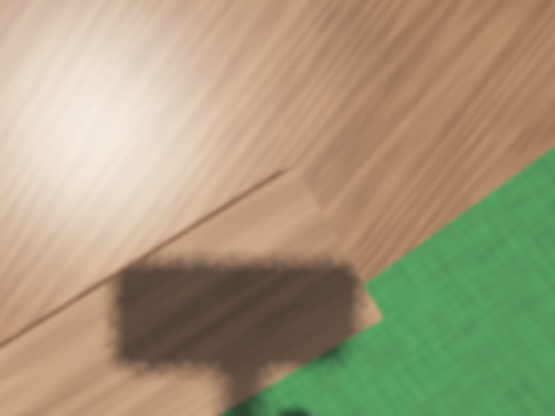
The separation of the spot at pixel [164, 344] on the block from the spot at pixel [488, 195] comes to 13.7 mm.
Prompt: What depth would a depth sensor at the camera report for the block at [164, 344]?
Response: Approx. 18.9 cm.

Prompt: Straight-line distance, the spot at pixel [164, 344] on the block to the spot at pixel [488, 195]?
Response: I think there's been a mix-up: it looks like 13.7 cm, not 13.7 mm.

